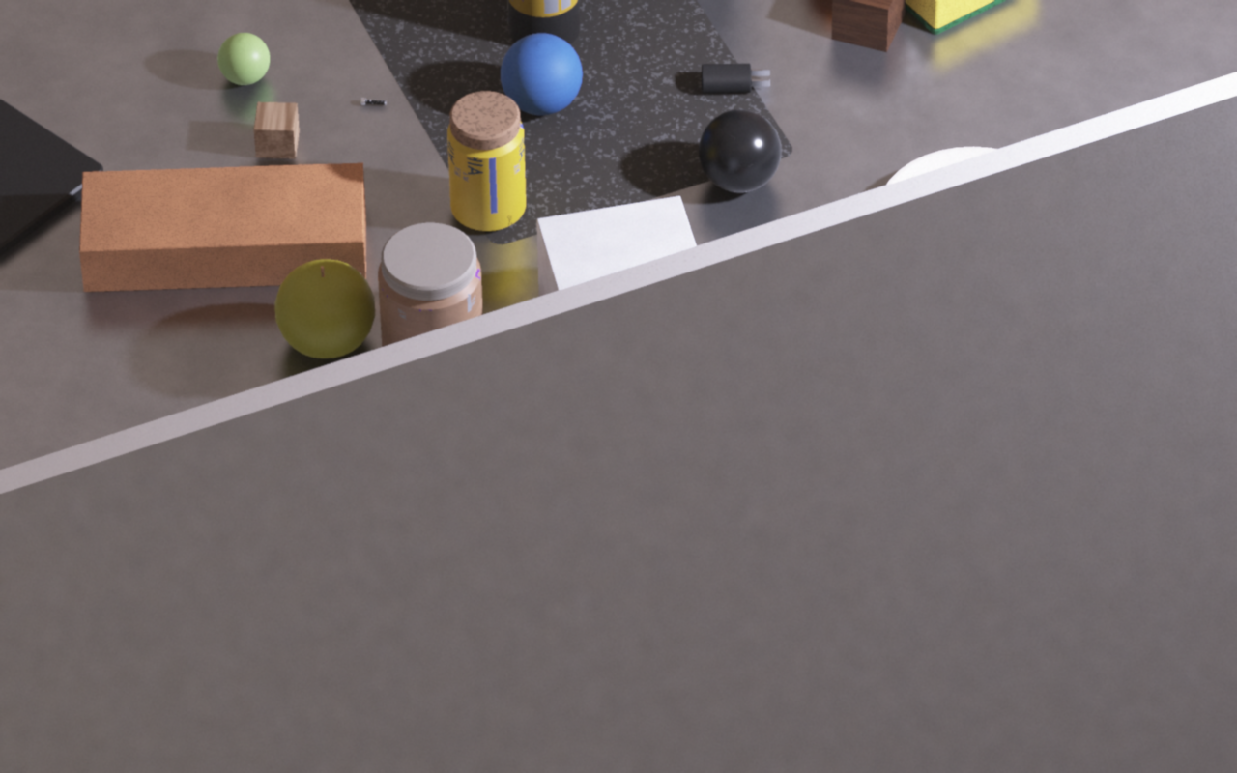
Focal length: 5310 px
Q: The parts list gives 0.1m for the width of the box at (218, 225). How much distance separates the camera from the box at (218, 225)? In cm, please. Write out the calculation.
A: Actual span ≈ 10.0 cm (given)
Edge pixels: (220, 167), (224, 286)
Apparent span = √((224 − 220)² + (286 − 167)²) = 119 px
Distance from the camera = focal length × actual span / apparent span = 5310 × 10.0 / 119 = 446.2 cm
